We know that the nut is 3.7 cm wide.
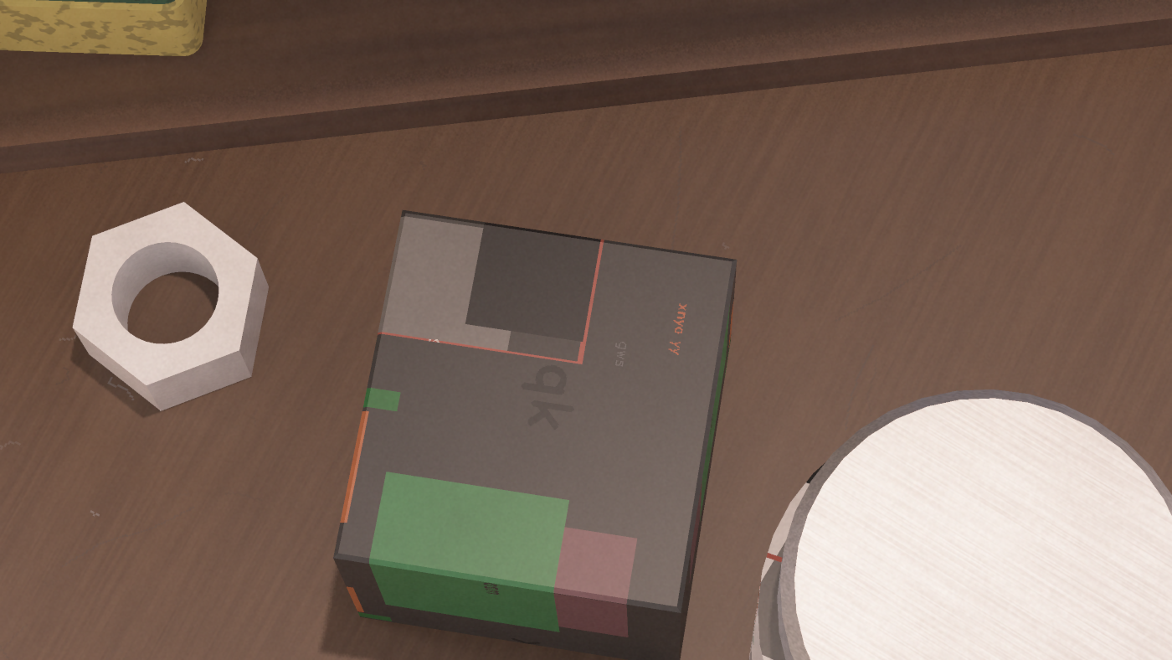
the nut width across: 3.7 cm
